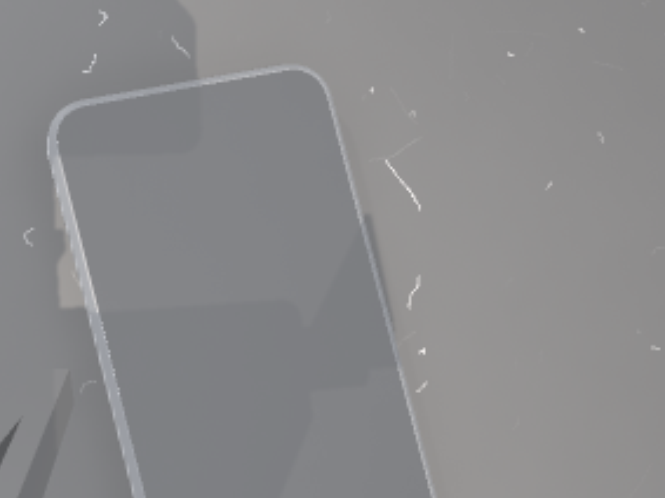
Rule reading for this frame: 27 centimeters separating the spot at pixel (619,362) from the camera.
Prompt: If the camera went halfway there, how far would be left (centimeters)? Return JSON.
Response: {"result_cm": 13.5}

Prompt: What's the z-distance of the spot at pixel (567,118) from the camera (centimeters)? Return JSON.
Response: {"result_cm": 27.5}

